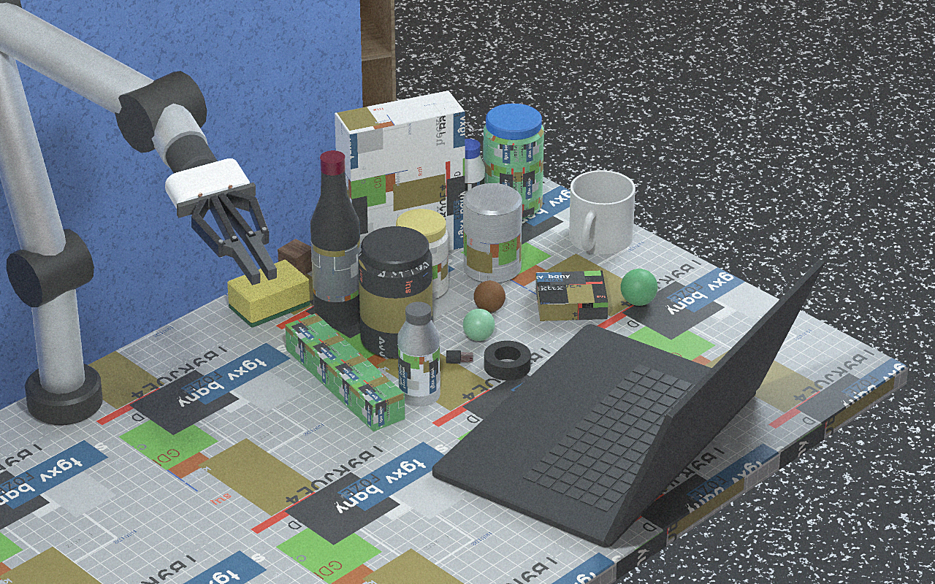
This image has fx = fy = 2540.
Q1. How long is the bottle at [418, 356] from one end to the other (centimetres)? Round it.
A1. ~13 cm.

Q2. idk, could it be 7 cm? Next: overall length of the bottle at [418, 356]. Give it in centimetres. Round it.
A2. ~13 cm.

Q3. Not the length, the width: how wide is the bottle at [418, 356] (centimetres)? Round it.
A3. ~5 cm.

